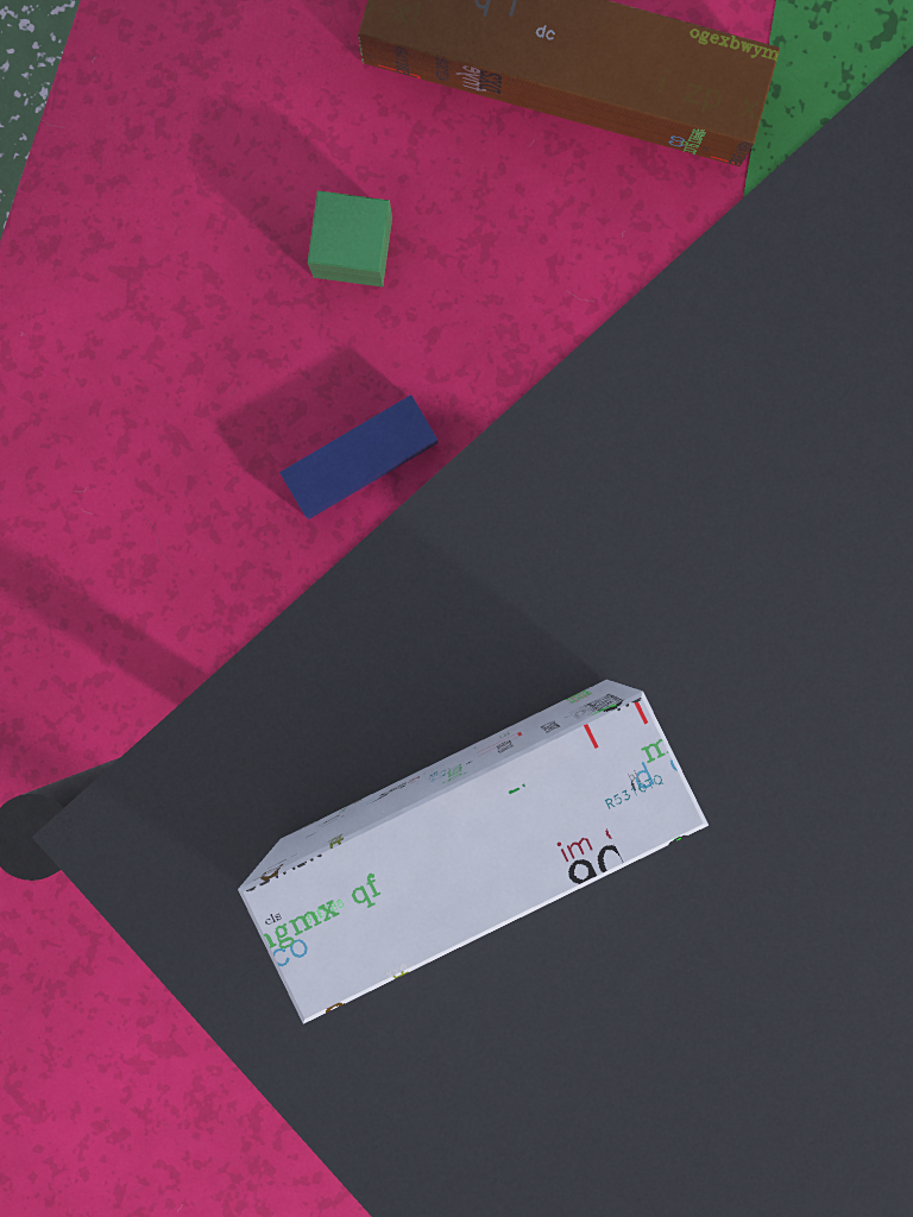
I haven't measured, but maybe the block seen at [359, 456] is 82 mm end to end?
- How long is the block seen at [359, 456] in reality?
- 71 mm.
